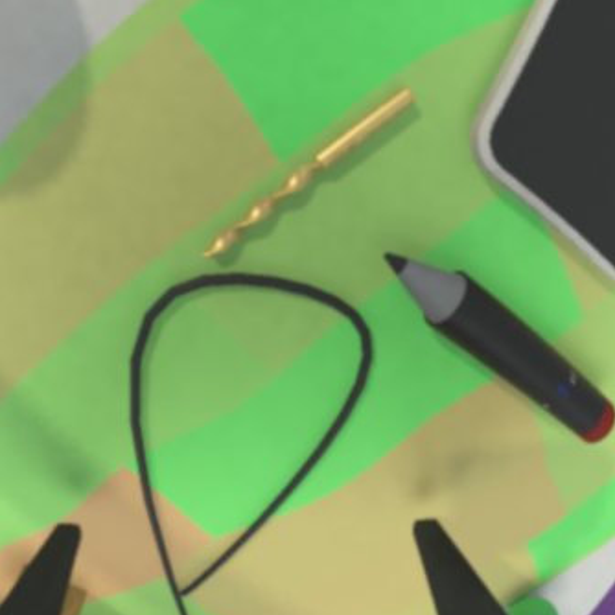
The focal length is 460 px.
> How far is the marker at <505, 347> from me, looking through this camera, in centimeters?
10.8 cm
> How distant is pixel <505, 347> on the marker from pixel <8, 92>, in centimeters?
13.8 cm
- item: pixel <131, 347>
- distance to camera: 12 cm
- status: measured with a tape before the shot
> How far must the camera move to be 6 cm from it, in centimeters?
6 cm
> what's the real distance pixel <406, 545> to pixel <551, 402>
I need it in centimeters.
8.1 cm
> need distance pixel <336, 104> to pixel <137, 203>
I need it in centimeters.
5.4 cm
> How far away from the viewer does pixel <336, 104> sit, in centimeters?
10.3 cm
